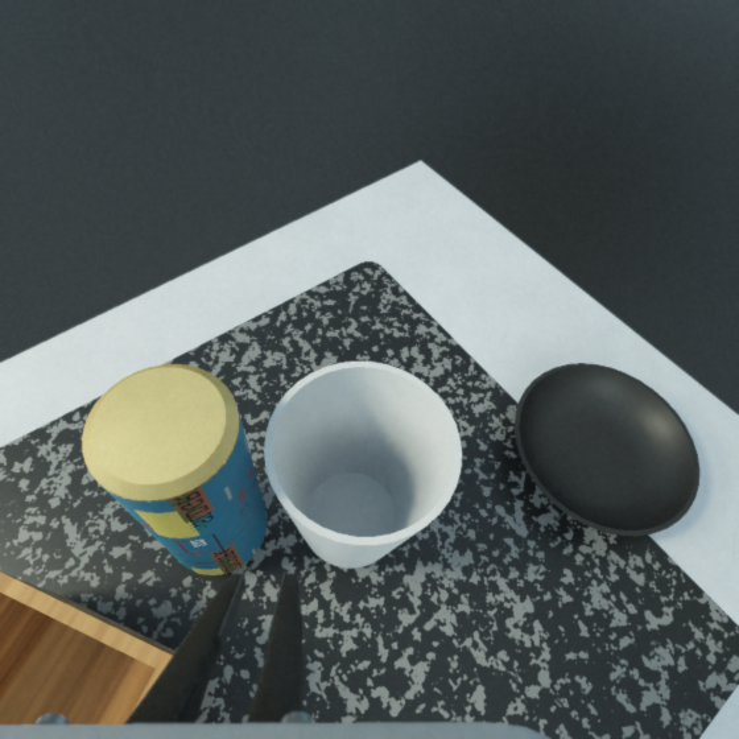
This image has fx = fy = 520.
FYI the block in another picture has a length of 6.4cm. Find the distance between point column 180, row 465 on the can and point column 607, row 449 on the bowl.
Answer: roughly 27.2cm
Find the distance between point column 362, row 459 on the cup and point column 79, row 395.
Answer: roughly 18.5cm
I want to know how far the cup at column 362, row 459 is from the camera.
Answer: 30.2cm.
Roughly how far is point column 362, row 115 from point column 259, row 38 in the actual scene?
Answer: That's roughly 64.7cm.
